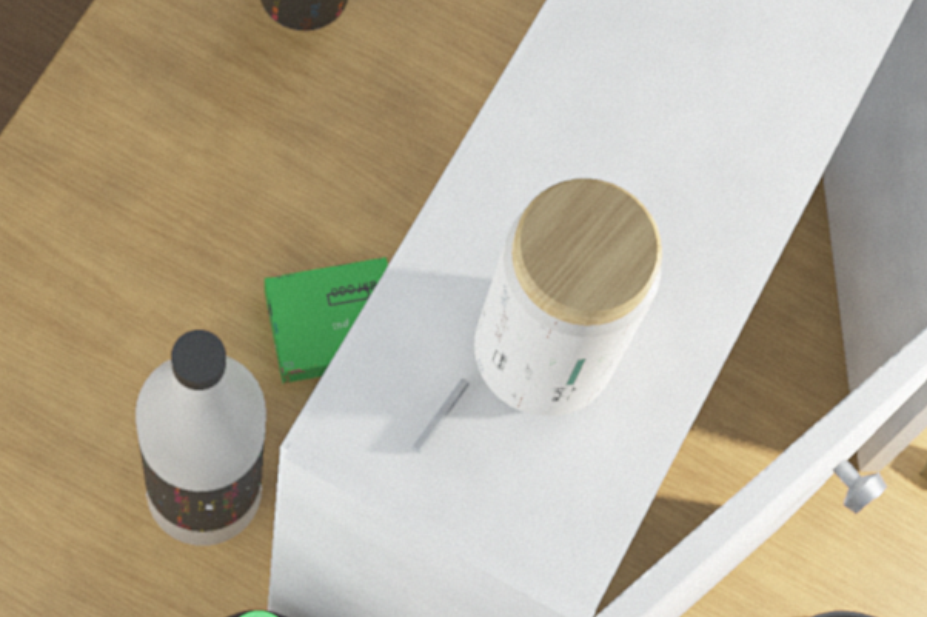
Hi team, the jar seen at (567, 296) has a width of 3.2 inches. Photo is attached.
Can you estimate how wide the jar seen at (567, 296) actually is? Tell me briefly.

From what you told me, 3.2 inches.

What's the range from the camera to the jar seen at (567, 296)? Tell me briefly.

47.7 inches from the camera.

